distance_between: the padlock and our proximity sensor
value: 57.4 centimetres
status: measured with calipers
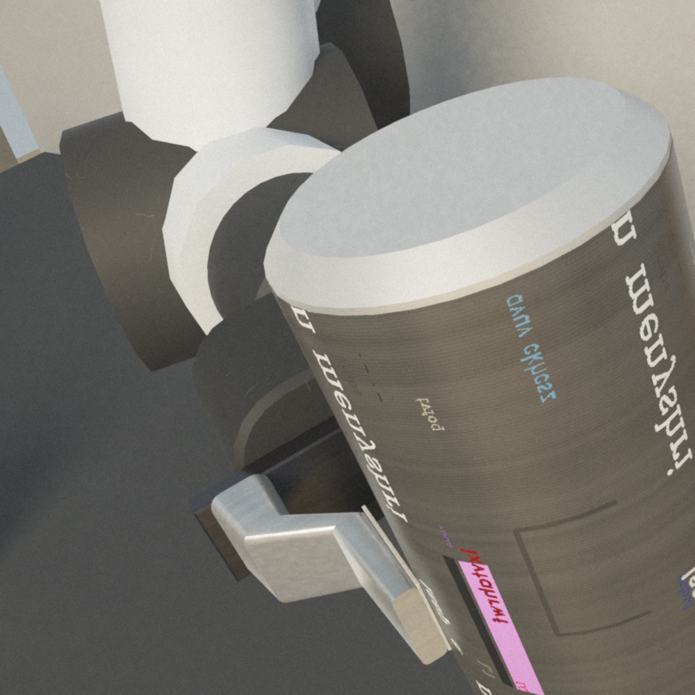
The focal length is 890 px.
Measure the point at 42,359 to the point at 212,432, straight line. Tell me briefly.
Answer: I get 20.3 centimetres.
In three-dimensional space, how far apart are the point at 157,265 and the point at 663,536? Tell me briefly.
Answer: Estimated: 21.3 centimetres.
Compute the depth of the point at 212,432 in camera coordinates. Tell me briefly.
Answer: Somewhere near 51 centimetres.
